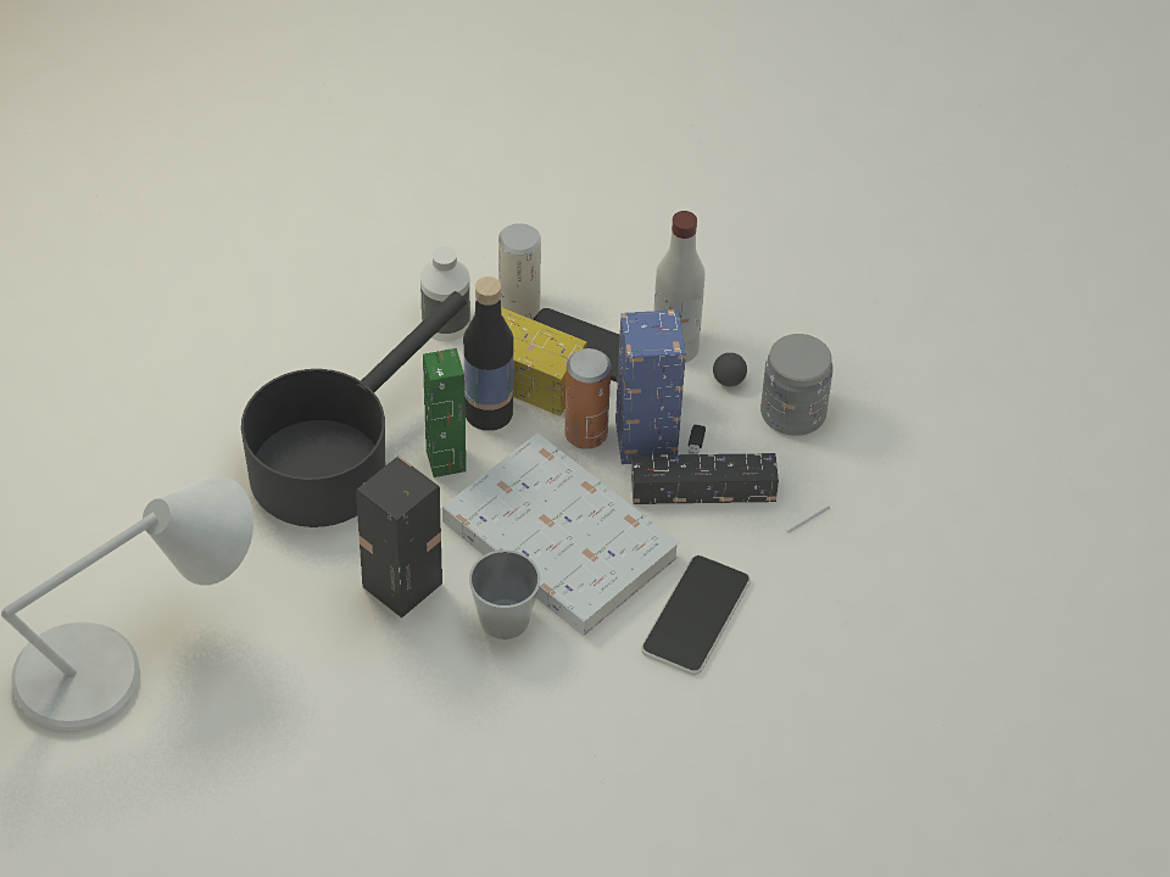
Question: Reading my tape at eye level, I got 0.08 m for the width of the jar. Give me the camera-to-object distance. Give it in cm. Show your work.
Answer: Actual size = 8.0 cm (your figure)
Endpoints: (764, 380), (829, 389)
Size in pixels = sqrt((829 - 764)**2 + (389 - 380)**2) = 66 px
Focal length ~ 2690 px
Depth = focal length * actual size / size in pixels = 2690 * 8.0 / 66 = 326.1 cm
